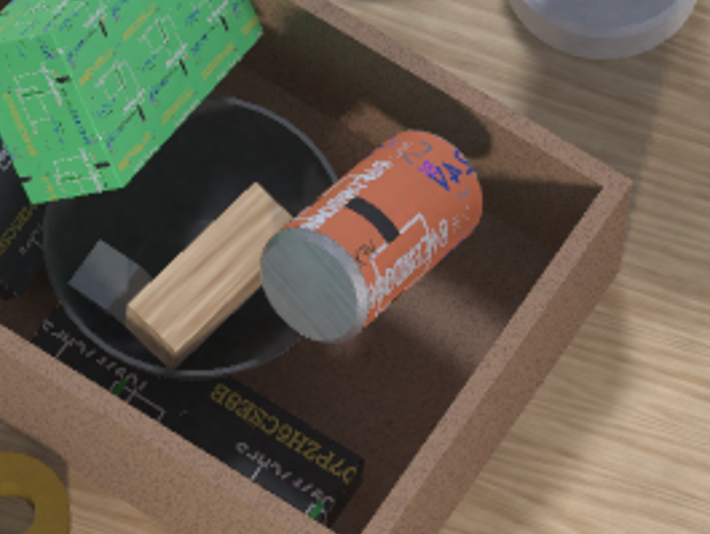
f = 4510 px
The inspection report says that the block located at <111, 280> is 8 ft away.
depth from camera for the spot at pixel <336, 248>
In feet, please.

~7.7 ft

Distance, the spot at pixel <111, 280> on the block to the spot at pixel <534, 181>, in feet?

~0.8 ft

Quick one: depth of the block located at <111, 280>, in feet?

8 ft

